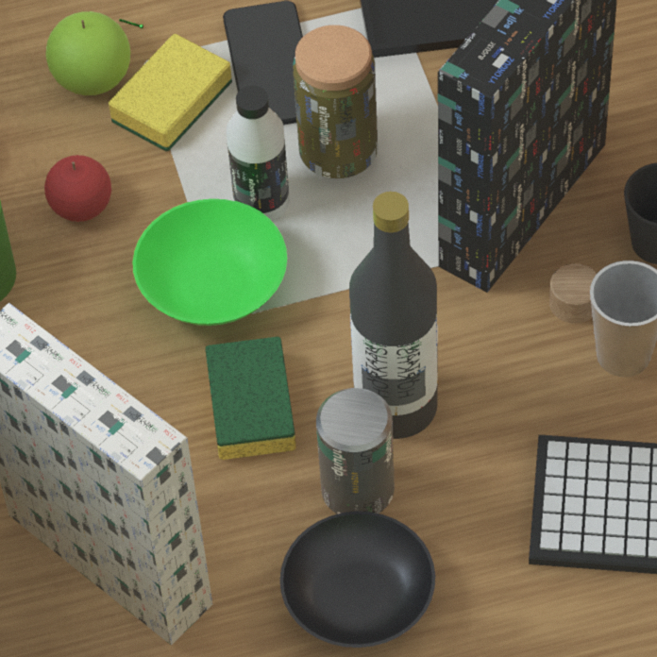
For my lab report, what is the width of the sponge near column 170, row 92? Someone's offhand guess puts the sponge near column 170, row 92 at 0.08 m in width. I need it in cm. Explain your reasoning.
Distance ≈ 259.5 cm
Opposite edges: (143, 66), (198, 117)
Apparent size = √((198 − 143)² + (117 − 66)²) = 75 px
Focal length ≈ 2620 px
Real size = distance × apparent size / focal length = 259.5 × 75 / 2620 = 7.4 cm
